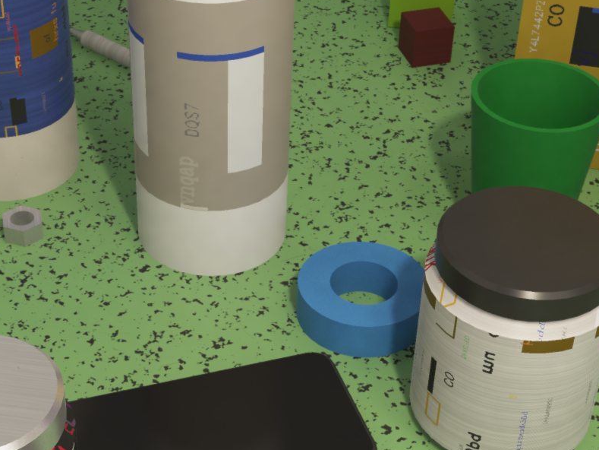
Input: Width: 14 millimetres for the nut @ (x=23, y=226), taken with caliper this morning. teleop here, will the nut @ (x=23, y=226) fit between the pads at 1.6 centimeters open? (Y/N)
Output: Y.
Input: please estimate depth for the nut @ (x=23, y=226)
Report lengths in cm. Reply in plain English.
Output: 51.8 centimeters from the camera.
